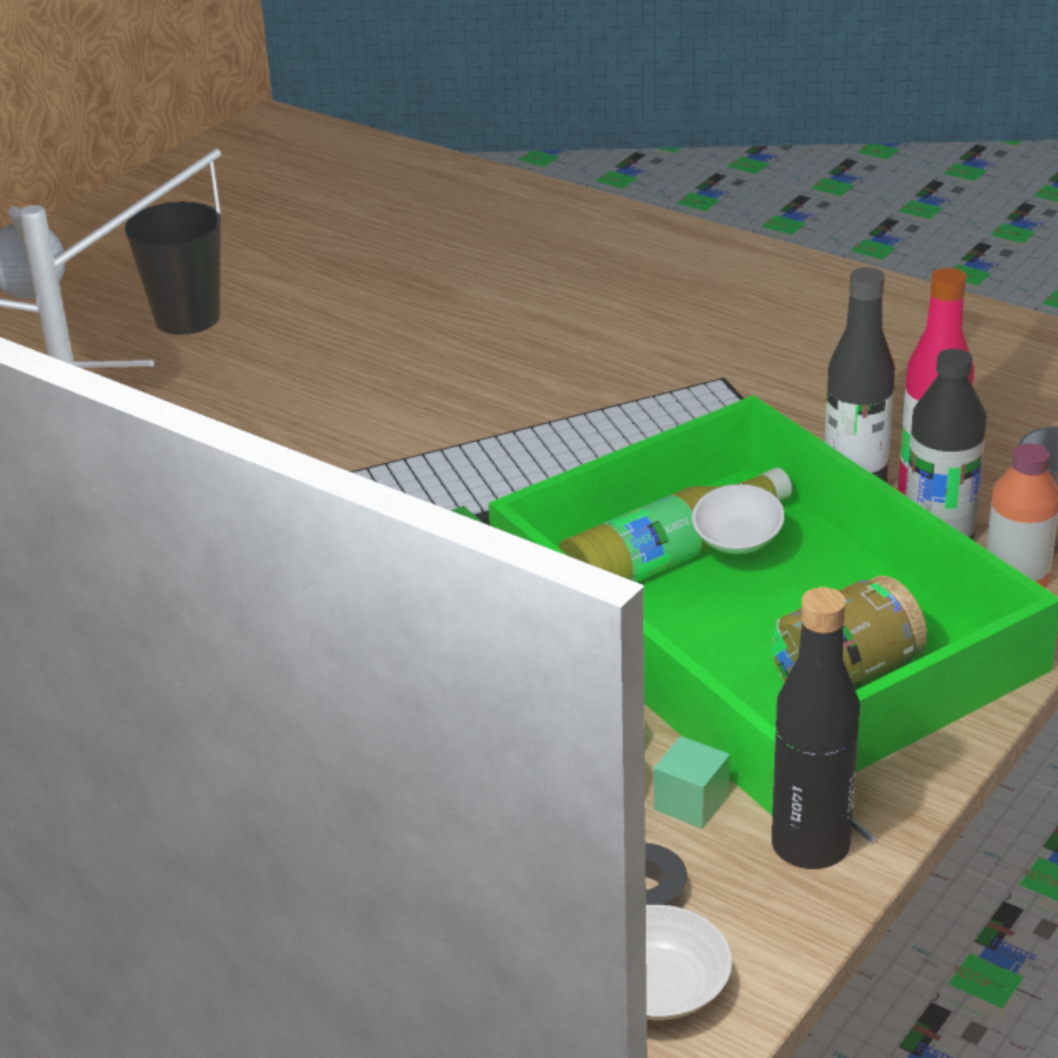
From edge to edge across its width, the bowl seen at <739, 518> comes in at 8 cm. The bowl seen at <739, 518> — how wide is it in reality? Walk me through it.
Actual span ≈ 8.0 cm (your figure)
So the width is 8.0 cm.
